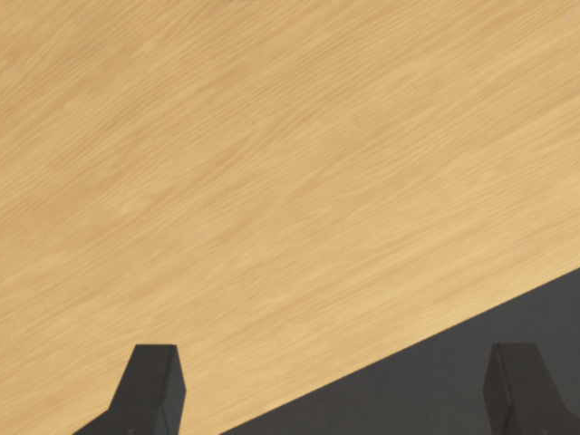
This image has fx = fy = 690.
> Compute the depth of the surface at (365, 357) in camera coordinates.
593mm
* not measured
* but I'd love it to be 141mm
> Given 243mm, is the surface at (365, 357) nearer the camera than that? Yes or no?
No
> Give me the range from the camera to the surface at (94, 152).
474mm
